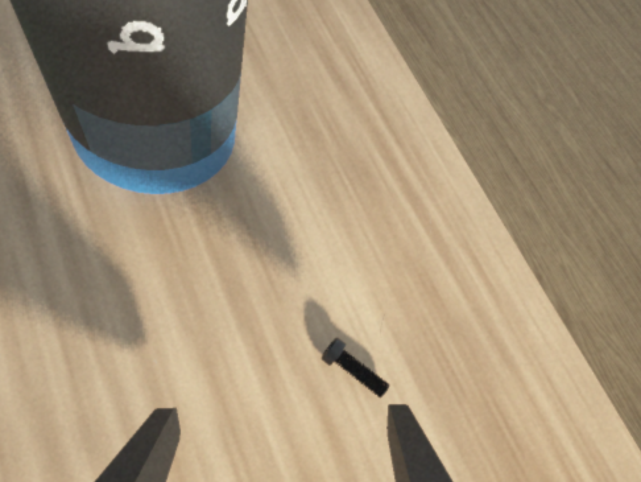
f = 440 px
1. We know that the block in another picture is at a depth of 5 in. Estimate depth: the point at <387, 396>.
6 in
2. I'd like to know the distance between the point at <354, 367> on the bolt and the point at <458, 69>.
65 in
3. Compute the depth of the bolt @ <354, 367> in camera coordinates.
6 in
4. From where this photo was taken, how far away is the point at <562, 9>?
75 in
